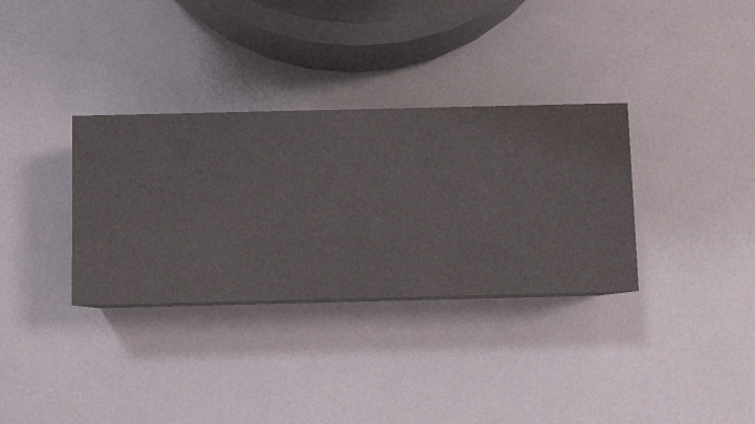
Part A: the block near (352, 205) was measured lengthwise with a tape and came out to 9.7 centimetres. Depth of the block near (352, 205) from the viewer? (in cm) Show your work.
Actual size = 9.7 cm (as stated)
Edge pixels: (72, 212), (632, 199)
Size in the image = sqrt((632 - 72)^2 + (212 - 199)^2) = 560 px
Focal length ≈ 1130 px
Distance = focal length * actual size / size in the image = 1130 * 9.7 / 560 = 19.6 cm
